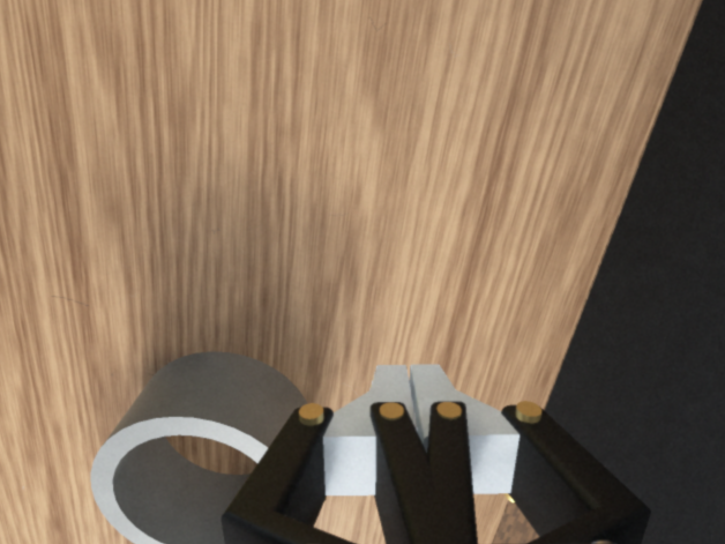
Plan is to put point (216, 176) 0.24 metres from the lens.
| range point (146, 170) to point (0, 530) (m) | 0.27 |
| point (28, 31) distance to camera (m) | 0.18 |
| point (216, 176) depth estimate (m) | 0.2 |
